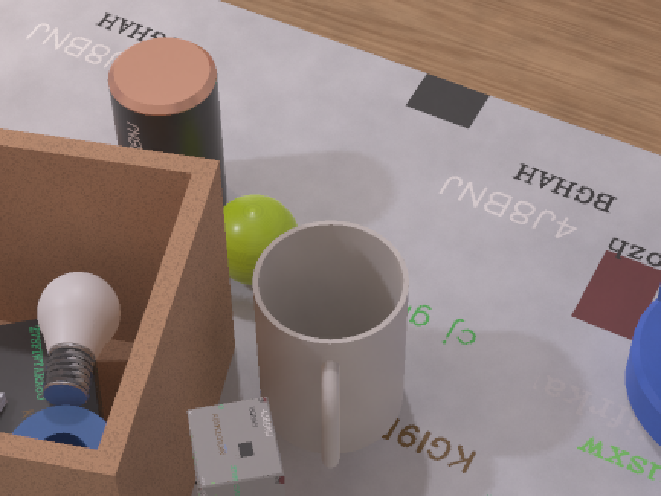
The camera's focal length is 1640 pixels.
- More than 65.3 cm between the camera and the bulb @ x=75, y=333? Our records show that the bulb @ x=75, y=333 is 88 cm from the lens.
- Yep
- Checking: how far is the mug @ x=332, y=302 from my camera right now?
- 97.9 cm
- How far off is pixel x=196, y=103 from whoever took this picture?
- 97.2 cm
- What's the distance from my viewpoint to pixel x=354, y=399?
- 91.5 cm
